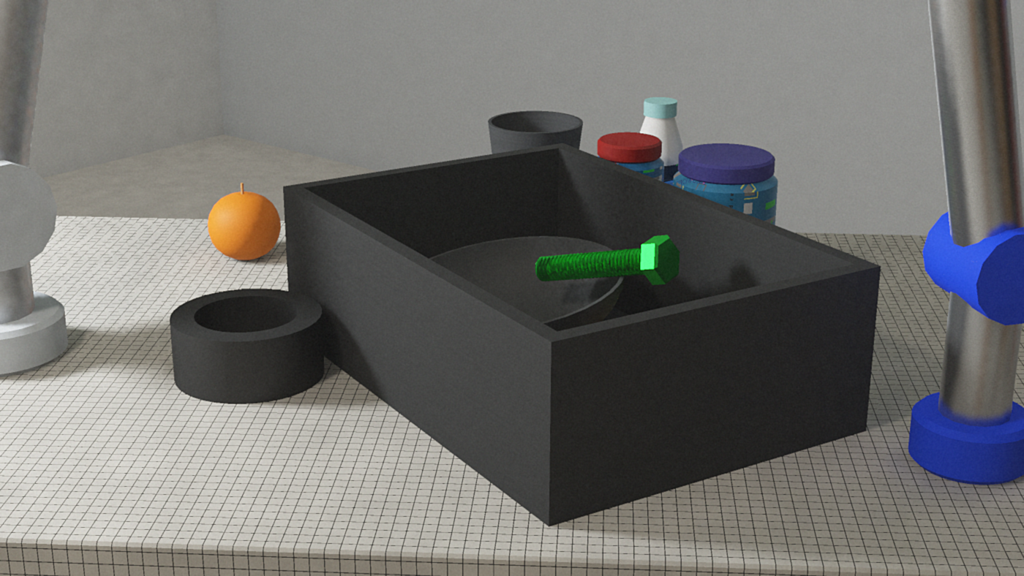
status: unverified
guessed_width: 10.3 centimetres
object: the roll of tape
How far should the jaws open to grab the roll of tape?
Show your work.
Distance ≈ 111.0 cm
Endpoints: (172, 350), (323, 342)
Size in pixels = √((323 - 172)² + (350 - 342)²) = 151 px
Focal length ≈ 1530 px
Real size = distance × size in pixels / focal length = 111.0 × 151 / 1530 = 11.0 cm
